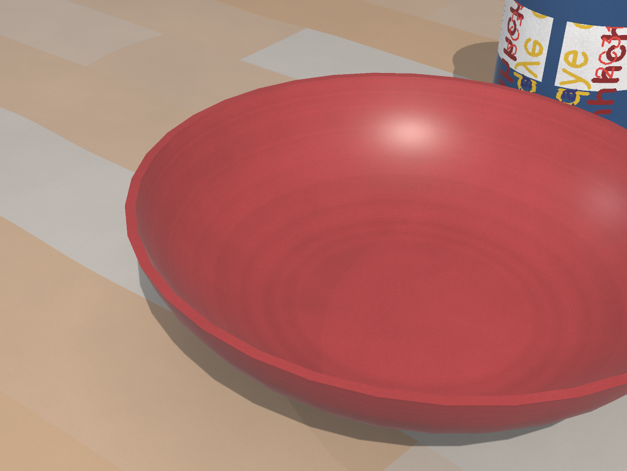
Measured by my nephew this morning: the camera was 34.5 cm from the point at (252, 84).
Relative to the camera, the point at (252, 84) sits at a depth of 34.5 cm.
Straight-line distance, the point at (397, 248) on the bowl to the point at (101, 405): 9.2 cm.
